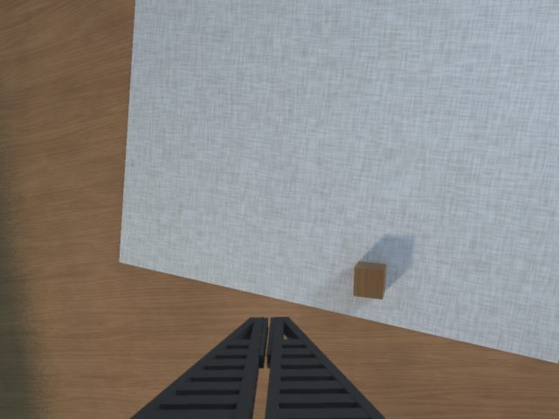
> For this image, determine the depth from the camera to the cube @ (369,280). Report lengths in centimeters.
Approximately 32.1 cm.
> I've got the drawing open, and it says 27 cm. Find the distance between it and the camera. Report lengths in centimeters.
It's 27 cm away.
